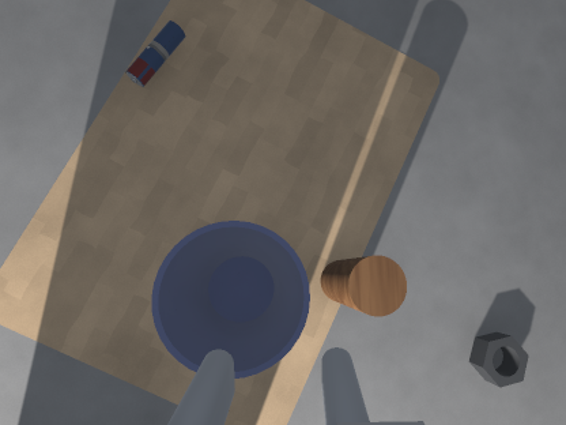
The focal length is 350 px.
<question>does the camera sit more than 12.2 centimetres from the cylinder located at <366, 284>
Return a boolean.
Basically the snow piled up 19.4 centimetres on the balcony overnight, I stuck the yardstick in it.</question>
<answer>True</answer>
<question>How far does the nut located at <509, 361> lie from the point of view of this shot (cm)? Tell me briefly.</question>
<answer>24.3 centimetres from the camera.</answer>
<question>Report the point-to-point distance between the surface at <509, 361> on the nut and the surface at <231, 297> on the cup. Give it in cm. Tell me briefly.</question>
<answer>approx 21 centimetres</answer>
